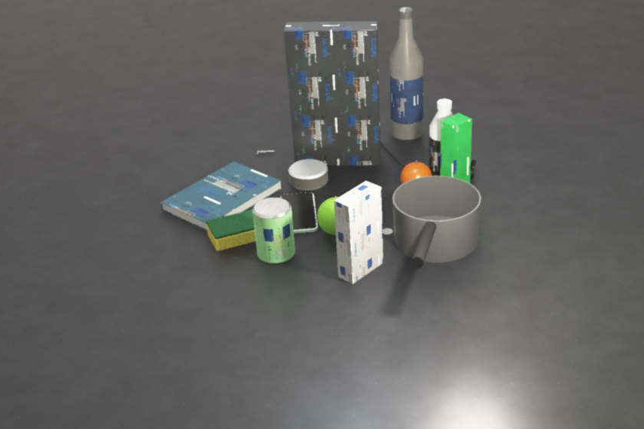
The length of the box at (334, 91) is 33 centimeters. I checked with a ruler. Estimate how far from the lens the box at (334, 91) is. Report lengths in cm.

approx. 214 centimeters

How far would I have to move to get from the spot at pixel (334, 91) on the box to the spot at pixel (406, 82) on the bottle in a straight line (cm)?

approx. 20 centimeters

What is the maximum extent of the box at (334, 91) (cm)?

33 centimeters

